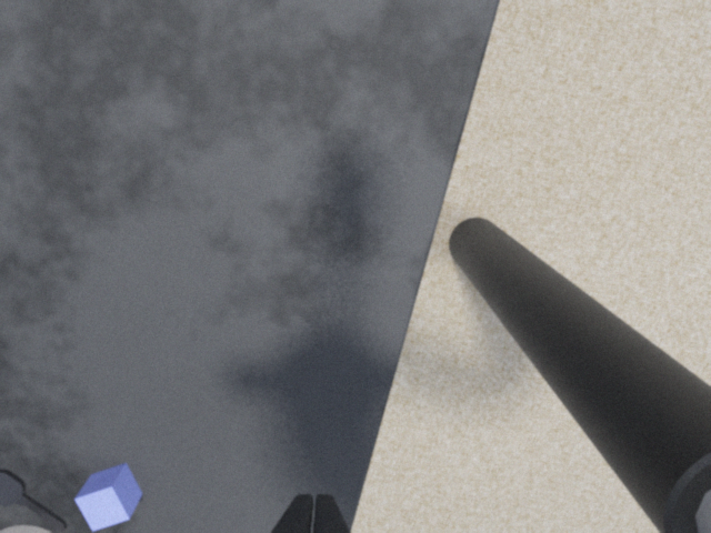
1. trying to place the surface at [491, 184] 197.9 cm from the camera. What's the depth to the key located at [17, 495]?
about 33.3 cm
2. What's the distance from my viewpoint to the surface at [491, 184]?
about 96.3 cm
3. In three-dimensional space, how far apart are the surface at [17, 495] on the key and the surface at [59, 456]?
about 3.4 cm
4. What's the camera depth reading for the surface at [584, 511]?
about 113.4 cm
